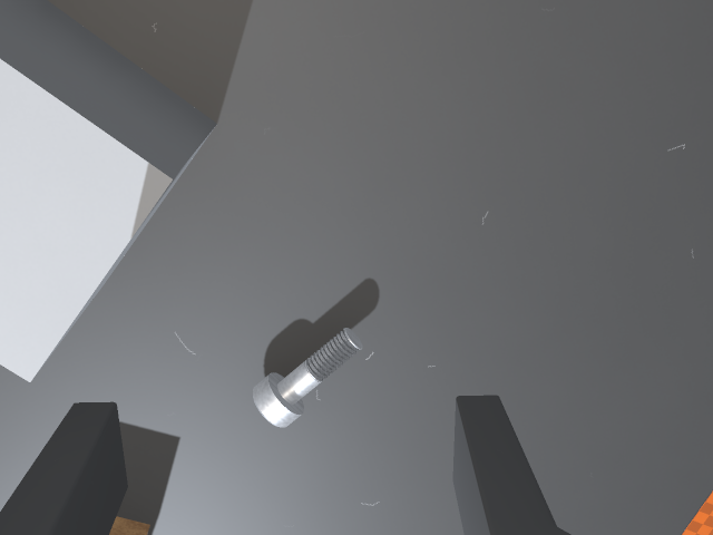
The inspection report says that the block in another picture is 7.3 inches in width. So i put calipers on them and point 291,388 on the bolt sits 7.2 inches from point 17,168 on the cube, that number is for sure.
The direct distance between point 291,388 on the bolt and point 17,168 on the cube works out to 7.2 inches.
